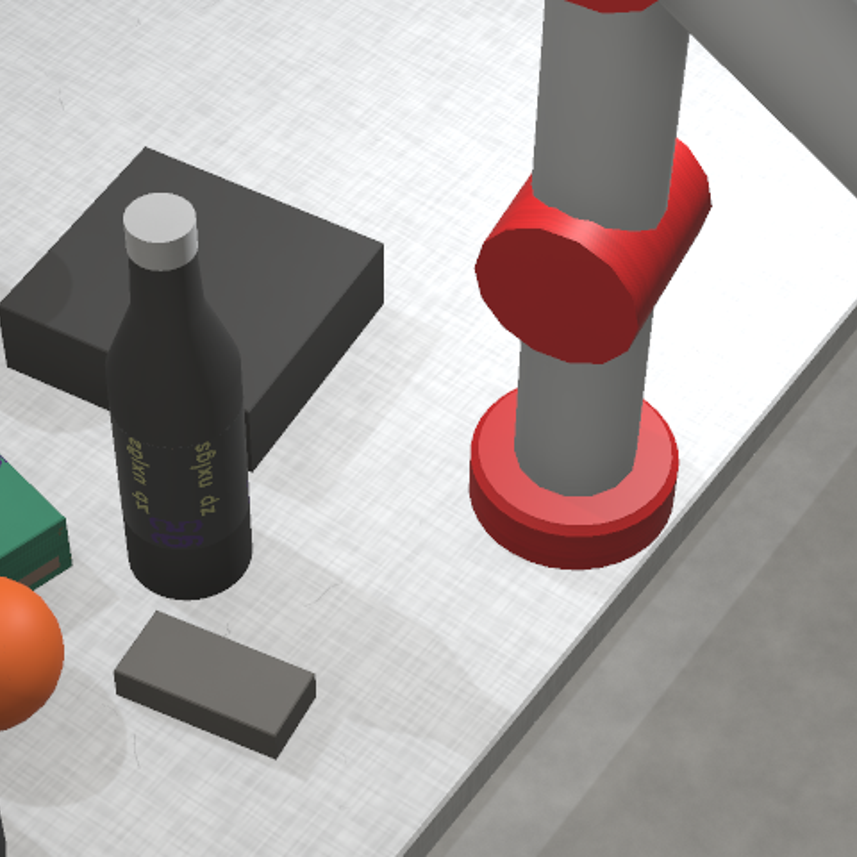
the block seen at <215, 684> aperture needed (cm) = 4.3
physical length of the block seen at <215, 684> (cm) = 8.8
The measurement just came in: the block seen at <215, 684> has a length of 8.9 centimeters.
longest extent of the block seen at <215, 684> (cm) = 8.9
